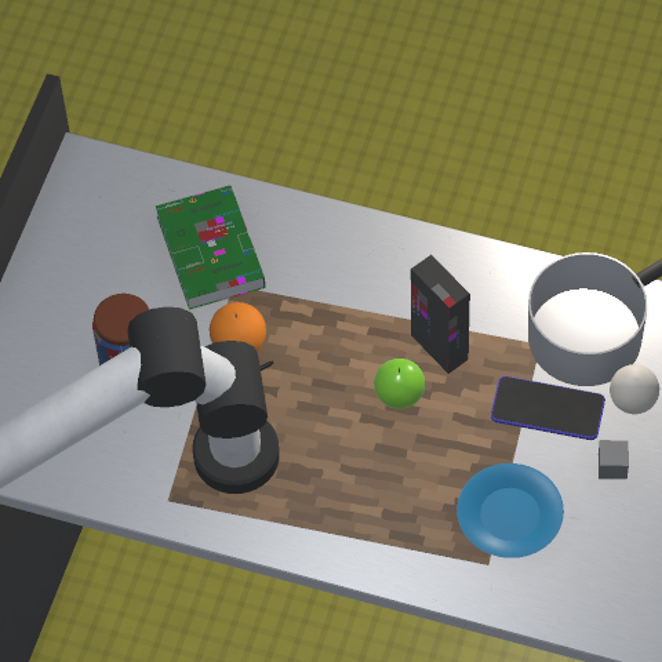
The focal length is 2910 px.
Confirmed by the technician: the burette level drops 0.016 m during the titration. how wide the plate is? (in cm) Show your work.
Distance from the camera ≈ 406.0 cm
Edges: (458, 510), (563, 510)
Size in pixels = 563 - 458 = 105 px
Real size = distance from the camera * size in pixels / focal length = 406.0 * 105 / 2910 = 14.6 cm
